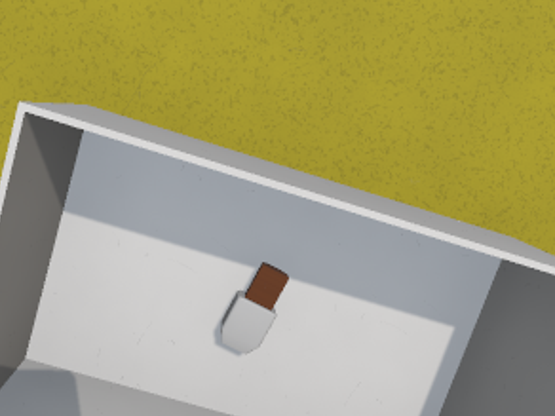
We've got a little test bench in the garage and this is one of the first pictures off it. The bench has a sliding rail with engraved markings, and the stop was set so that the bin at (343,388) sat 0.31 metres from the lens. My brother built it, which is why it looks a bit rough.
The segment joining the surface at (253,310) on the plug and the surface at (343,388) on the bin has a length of 0.065 metres.
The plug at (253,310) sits 0.287 metres from the camera.
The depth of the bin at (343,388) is 0.31 metres.
